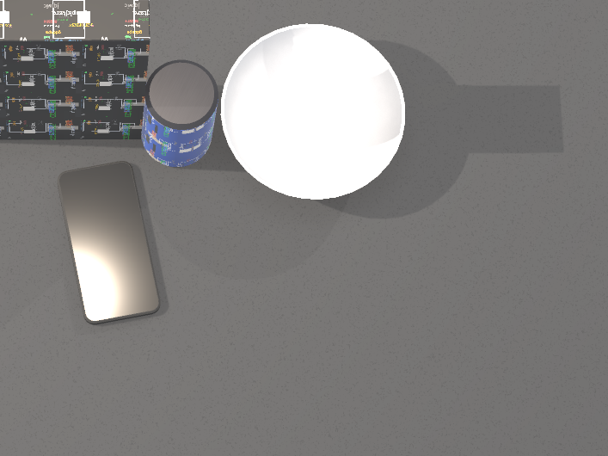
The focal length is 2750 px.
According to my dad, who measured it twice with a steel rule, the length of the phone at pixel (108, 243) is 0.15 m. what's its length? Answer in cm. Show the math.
Physical size ≈ 15.0 cm (given)
No estimate is needed, so the answer is 15.0 cm.
